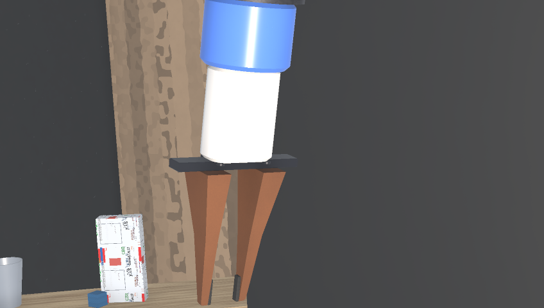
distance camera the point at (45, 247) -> Somewhere near 393.8 centimeters.
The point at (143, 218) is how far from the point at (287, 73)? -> That's roughly 348.6 centimeters.
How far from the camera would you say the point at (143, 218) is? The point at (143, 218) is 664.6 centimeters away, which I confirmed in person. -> 664.6 centimeters, going by the figure you gave.
